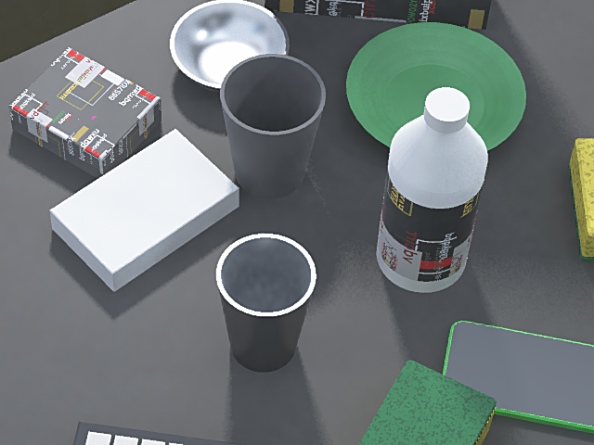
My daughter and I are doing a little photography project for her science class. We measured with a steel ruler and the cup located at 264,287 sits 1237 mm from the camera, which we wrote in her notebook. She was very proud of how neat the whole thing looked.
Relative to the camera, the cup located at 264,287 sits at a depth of 1237 mm.
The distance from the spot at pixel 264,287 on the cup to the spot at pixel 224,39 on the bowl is 278 mm.
